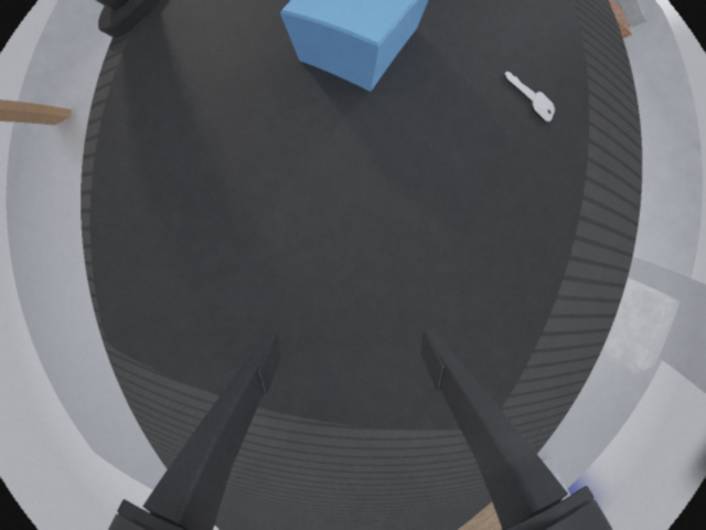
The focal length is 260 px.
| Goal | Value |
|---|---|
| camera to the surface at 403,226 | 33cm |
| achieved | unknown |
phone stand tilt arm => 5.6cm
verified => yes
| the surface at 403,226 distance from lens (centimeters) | 15 |
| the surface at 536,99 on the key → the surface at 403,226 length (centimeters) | 14 |
